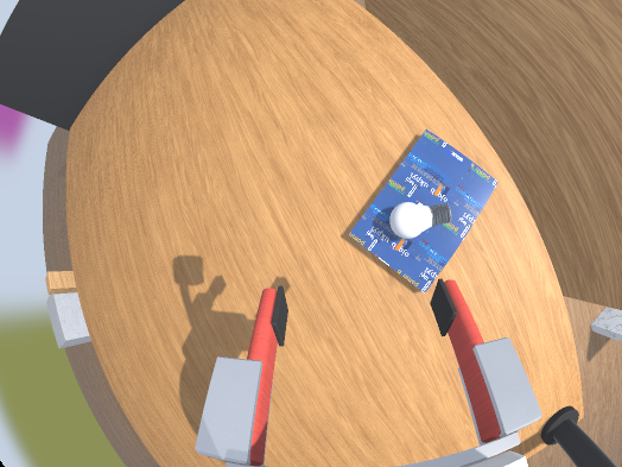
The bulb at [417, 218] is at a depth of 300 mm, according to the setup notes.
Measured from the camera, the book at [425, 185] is 343 mm away.
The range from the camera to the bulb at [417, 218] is 300 mm.
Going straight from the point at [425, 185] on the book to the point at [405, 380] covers 317 mm.
